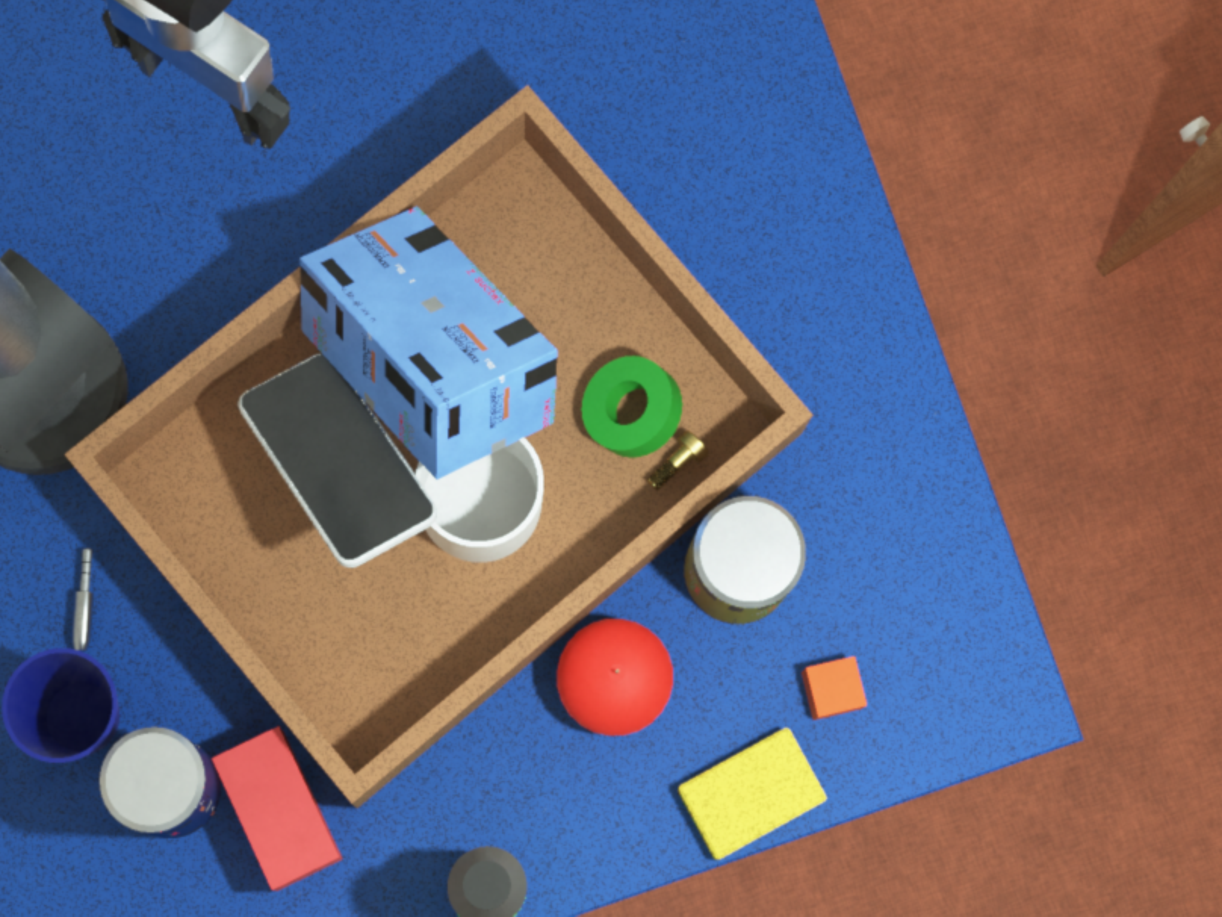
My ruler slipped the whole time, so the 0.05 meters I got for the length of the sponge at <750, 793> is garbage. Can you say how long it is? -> 0.08 meters
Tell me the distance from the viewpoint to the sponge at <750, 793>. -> 1.99 meters
